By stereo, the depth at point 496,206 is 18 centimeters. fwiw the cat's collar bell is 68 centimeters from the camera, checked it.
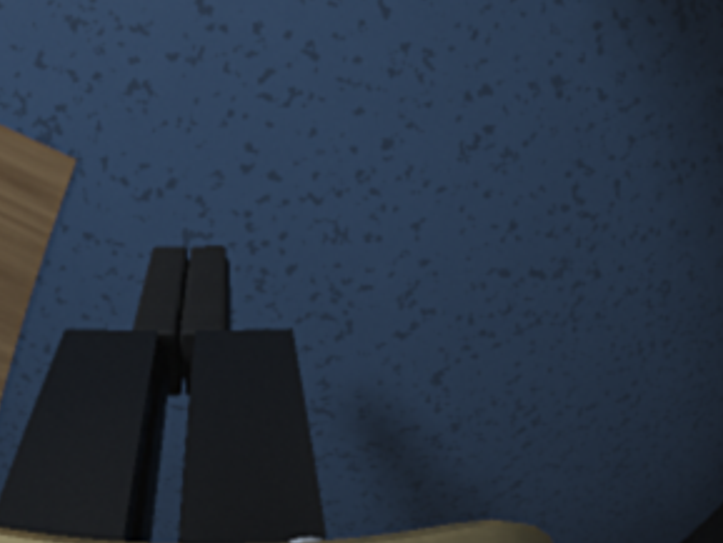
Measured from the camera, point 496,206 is 18 centimeters away.
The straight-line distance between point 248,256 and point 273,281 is 1.3 centimeters.
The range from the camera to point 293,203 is 16.6 centimeters.
